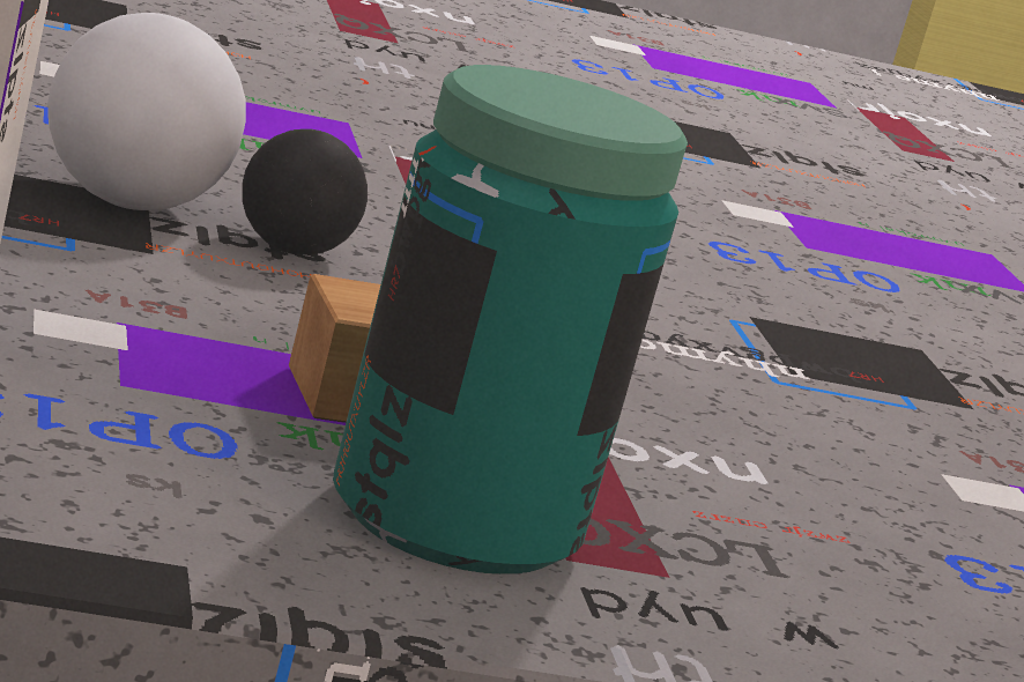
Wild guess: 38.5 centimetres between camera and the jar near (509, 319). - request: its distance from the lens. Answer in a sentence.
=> Seen from the camera, the jar near (509, 319) lies at a depth of 62.1 centimetres.
